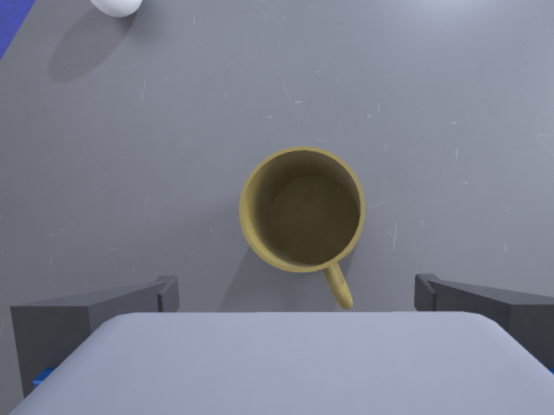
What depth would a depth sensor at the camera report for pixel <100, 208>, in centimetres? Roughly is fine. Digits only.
42
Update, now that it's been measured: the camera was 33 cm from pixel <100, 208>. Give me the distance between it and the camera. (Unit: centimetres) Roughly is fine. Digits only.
33
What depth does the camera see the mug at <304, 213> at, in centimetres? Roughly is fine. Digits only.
29
